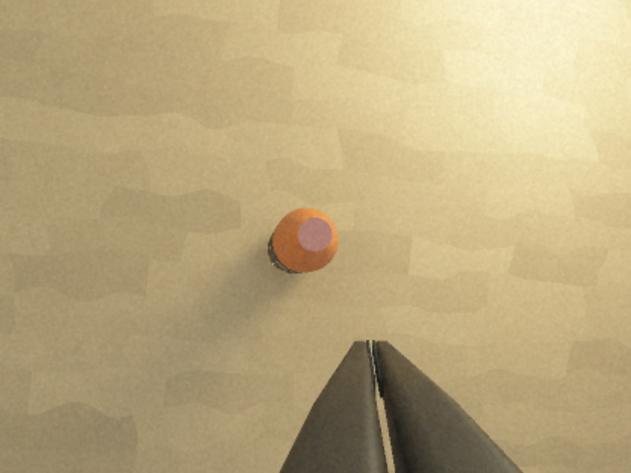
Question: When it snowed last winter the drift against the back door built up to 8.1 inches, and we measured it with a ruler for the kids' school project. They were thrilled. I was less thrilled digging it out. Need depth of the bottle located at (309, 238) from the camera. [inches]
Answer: ~17 inches

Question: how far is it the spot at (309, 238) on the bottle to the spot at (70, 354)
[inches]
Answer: ~14 inches

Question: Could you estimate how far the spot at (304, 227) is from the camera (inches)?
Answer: ~17 inches

